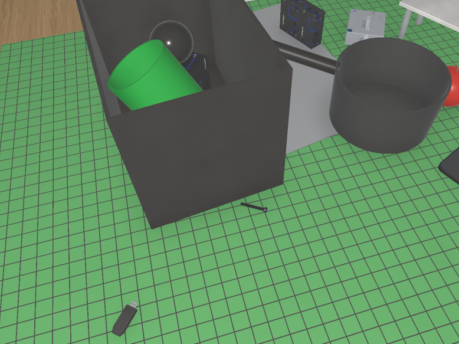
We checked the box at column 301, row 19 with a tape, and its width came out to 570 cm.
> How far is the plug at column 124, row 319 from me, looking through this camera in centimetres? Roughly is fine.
Roughly 50 cm from the viewpoint.
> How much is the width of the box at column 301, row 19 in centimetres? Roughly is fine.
Roughly 10 cm. The 570 cm figure must have the wrong number or unit.
